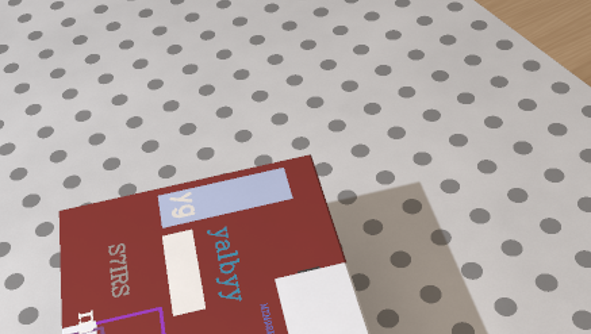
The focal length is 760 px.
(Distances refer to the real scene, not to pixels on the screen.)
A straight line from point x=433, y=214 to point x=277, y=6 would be 0.175 m long.
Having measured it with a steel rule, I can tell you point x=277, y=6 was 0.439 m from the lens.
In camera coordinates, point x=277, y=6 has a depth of 0.439 m.
